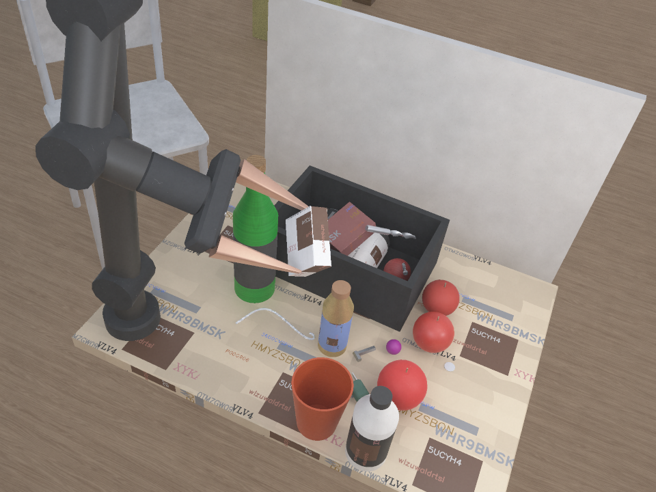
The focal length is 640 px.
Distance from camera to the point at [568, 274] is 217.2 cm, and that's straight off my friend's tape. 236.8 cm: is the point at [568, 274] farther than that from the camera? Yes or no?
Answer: No.
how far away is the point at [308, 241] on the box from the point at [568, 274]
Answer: Roughly 166.8 cm.
